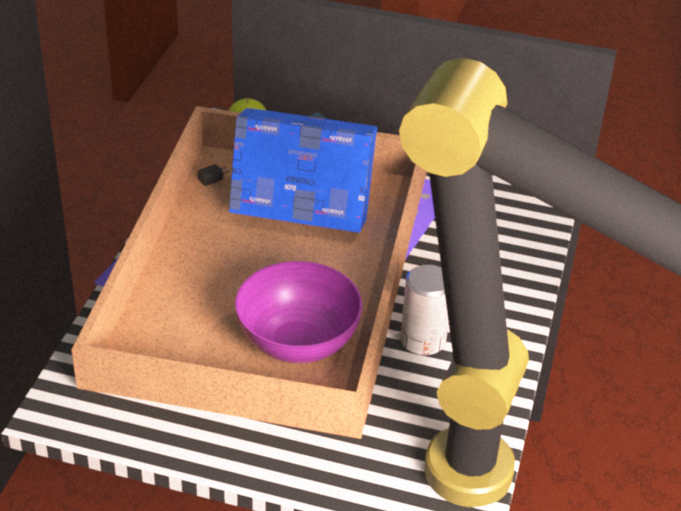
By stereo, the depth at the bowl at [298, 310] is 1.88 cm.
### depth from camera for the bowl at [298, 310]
1.88 cm can't be right. It looks like about 1.88 metres.

